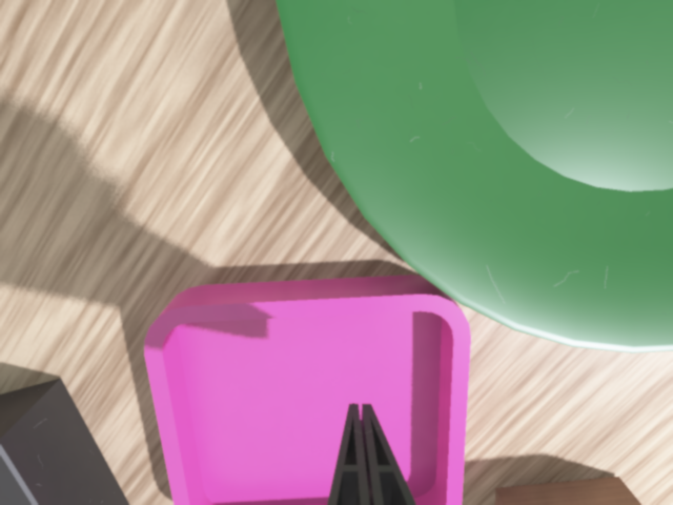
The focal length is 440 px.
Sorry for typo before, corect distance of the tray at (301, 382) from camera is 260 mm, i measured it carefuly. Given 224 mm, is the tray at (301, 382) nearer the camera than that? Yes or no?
No.

